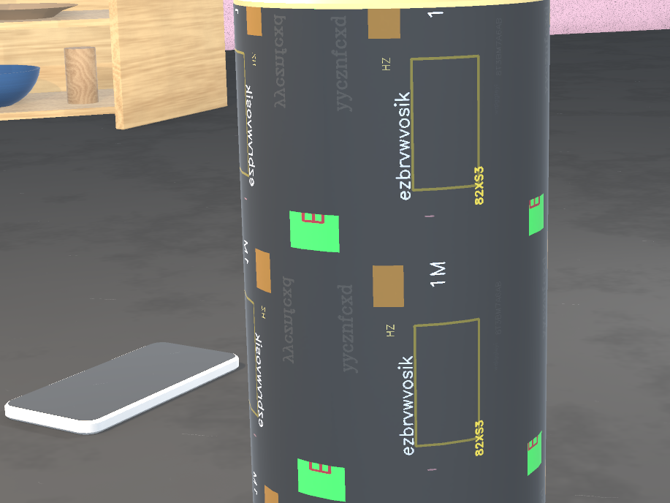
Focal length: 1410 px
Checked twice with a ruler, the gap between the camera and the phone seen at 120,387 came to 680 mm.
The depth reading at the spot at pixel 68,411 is 649 mm.
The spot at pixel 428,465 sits 225 mm from the camera.
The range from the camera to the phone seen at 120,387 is 680 mm.
